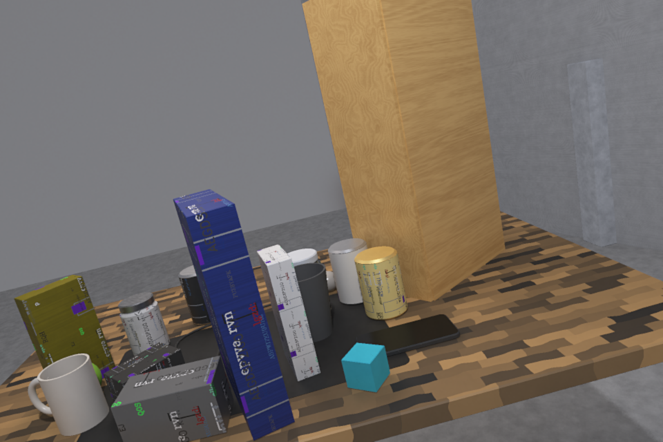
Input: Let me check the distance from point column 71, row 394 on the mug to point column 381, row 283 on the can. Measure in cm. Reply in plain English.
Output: Looks like 48.4 cm.
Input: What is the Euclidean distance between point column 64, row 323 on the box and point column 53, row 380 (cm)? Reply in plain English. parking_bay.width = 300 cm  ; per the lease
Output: 14.5 cm or so.
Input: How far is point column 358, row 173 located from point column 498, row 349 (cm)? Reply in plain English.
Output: Roughly 38.2 cm in a straight line.
